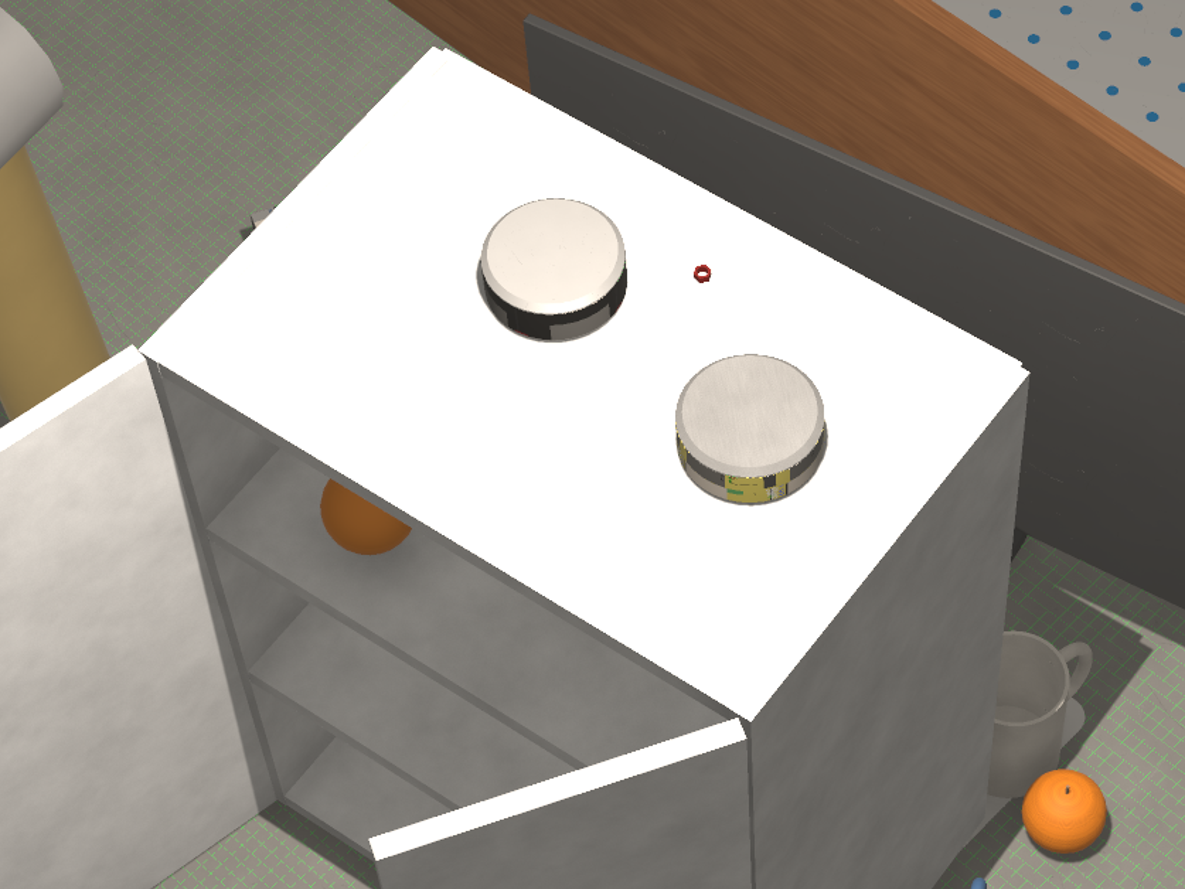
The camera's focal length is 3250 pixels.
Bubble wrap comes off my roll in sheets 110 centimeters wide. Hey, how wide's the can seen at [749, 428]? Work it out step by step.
Depth ≈ 183.5 cm
Endpoints: (676, 428), (824, 428)
Size in the image = 824 − 676 = 148 px
True size = depth × size in the image / focal length = 183.5 × 148 / 3250 = 8.4 cm
